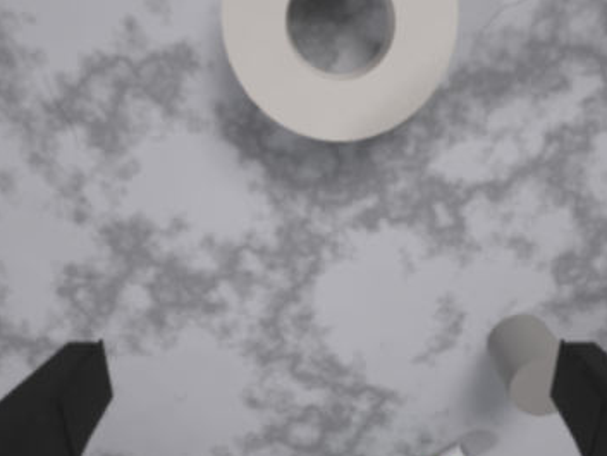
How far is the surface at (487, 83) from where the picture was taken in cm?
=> 18.4
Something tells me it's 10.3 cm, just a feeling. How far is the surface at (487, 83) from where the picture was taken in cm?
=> 18.4
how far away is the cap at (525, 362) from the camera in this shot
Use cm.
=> 19.1
